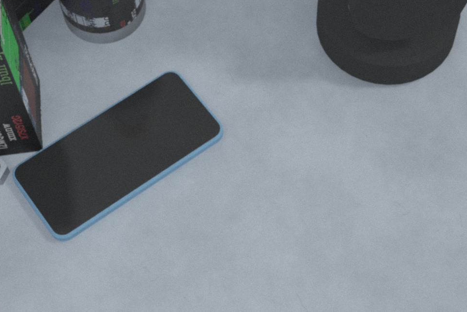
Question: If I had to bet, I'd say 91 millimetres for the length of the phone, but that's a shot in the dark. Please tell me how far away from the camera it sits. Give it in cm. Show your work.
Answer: Physical span ≈ 14.8 cm
Edges: (33, 208), (200, 98)
Span in pixels = sqrt((200 - 33)^2 + (208 - 98)^2) = 200 px
Focal length ≈ 1100 px
Depth = focal length * physical span / span in pixels = 1100 * 14.8 / 200 = 81.4 cm
